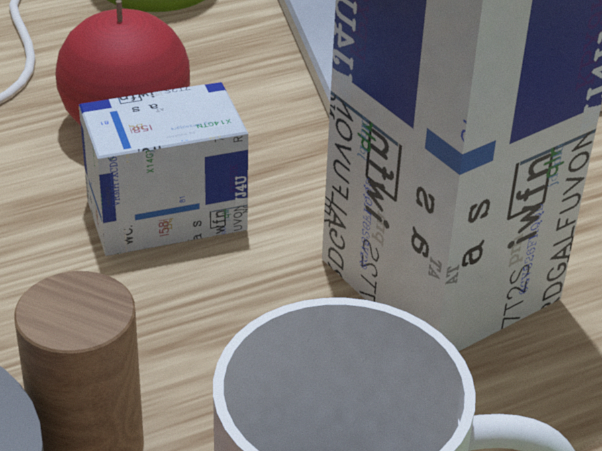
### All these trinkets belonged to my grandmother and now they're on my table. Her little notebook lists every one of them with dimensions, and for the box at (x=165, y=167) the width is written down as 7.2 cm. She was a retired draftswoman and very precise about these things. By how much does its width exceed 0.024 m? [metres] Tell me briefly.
That would be 0.048 m.

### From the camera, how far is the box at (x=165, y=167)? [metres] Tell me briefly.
The box at (x=165, y=167) sits 0.54 m from the camera.

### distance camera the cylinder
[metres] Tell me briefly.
In camera coordinates, the cylinder has a depth of 0.423 m.

